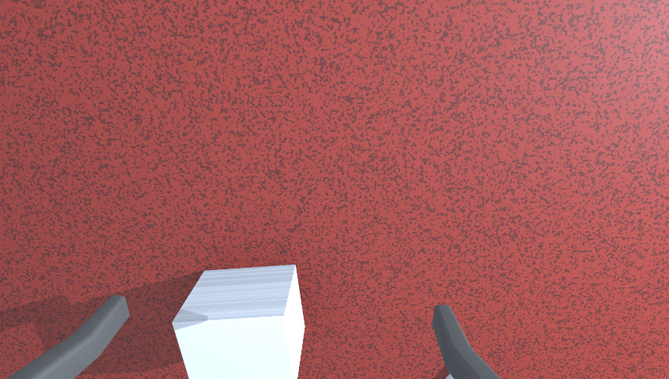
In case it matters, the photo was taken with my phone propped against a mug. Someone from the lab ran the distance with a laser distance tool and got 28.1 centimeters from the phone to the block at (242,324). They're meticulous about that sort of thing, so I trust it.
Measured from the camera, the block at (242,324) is 28.1 centimeters away.
